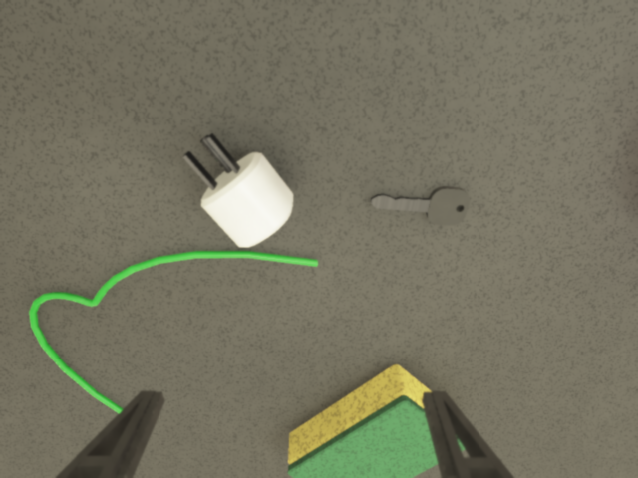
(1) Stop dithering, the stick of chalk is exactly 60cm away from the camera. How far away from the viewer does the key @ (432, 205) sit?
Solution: approx. 19.4cm
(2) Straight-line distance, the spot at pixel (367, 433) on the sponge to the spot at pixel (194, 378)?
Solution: approx. 11.6cm
